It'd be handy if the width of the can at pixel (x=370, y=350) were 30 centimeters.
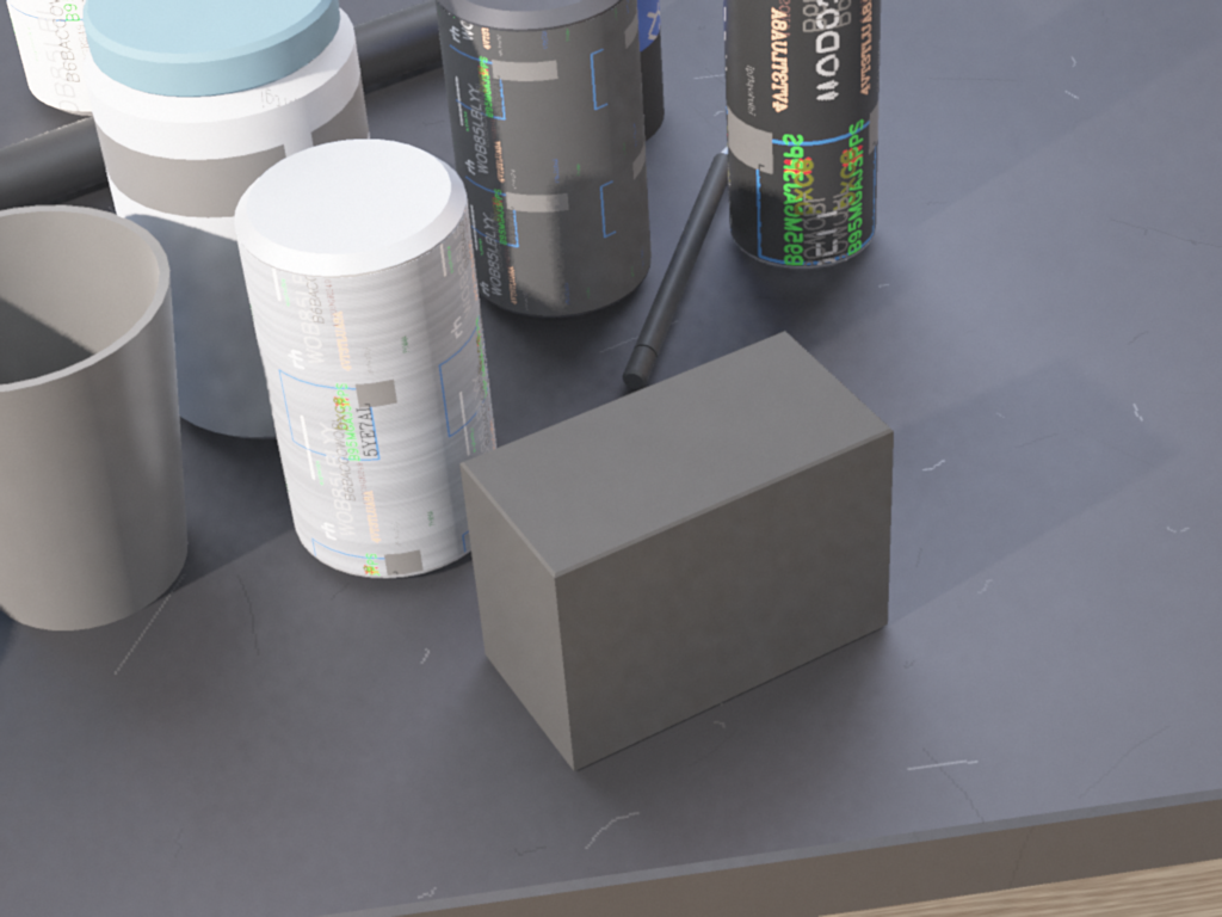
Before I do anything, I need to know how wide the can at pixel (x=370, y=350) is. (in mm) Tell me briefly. Edge to edge, the can at pixel (x=370, y=350) spans 64 mm.
